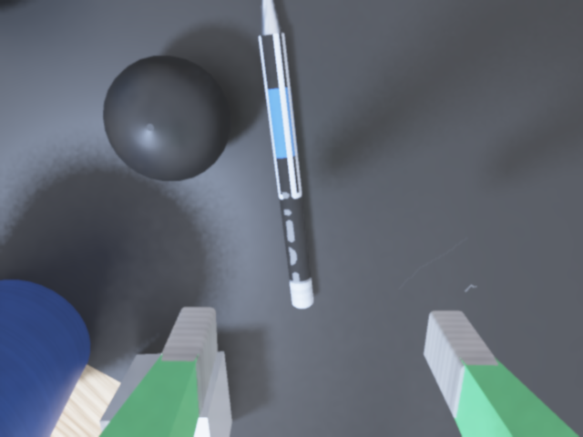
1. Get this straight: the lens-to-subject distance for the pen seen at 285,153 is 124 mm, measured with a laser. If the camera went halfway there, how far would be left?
62 mm
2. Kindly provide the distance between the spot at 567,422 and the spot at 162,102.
180 mm
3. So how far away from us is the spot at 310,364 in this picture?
155 mm
